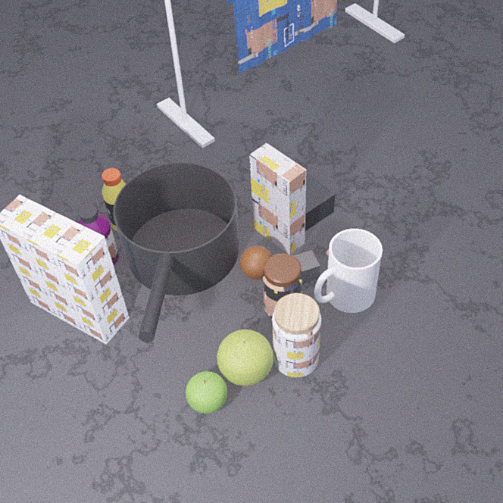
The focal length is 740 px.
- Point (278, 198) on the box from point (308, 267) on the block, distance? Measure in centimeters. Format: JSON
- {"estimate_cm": 12.4}
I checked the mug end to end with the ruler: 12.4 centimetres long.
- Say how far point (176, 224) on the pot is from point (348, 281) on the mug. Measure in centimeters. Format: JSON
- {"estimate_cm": 33}
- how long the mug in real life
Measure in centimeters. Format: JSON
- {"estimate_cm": 12.4}
